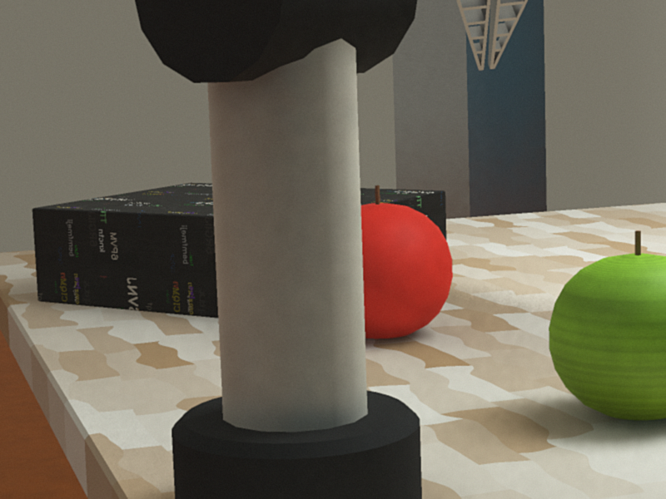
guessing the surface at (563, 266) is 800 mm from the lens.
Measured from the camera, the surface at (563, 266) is 1030 mm away.
